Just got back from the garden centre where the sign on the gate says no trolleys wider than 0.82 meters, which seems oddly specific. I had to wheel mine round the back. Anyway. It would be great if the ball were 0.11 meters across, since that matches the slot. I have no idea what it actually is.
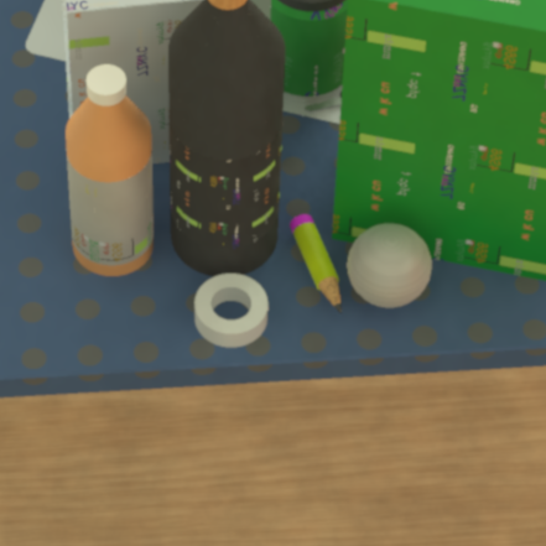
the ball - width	0.07 meters.
